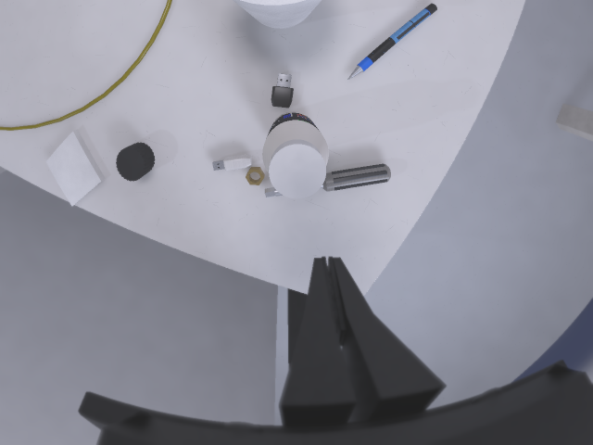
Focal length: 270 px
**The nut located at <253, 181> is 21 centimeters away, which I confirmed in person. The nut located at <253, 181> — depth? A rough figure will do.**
In camera coordinates, the nut located at <253, 181> has a depth of 21 centimeters.

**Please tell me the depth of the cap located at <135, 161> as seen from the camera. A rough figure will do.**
The cap located at <135, 161> has a depth from the camera of 18 centimeters.

